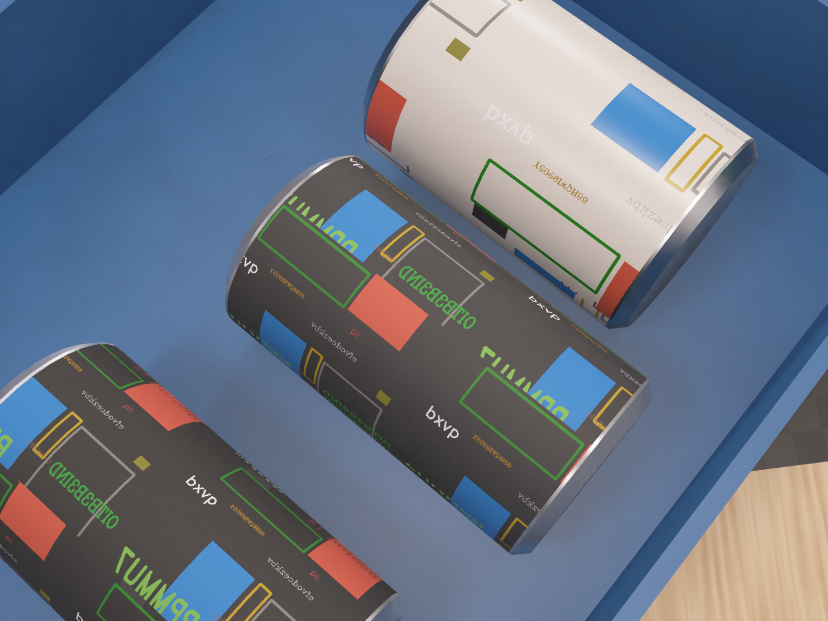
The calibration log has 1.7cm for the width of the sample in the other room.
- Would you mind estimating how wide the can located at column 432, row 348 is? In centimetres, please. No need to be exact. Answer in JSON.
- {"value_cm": 6}
